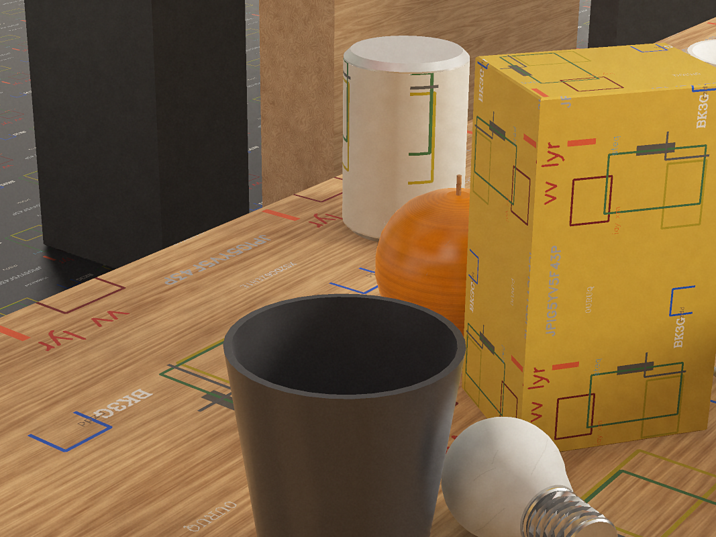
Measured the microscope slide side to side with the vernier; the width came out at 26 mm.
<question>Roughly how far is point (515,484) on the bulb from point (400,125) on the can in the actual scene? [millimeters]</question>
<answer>333 mm</answer>
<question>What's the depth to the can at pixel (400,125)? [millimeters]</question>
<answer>833 mm</answer>
